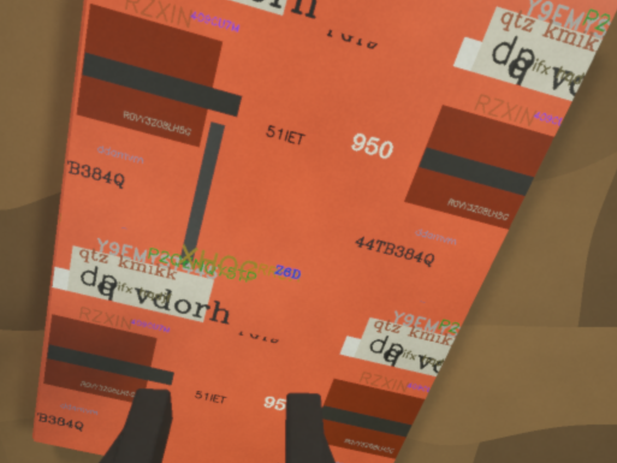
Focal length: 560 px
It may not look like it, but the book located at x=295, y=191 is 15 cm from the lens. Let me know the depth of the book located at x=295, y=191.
The camera is 15 cm from the book located at x=295, y=191.
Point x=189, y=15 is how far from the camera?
Depth: 13.1 cm.
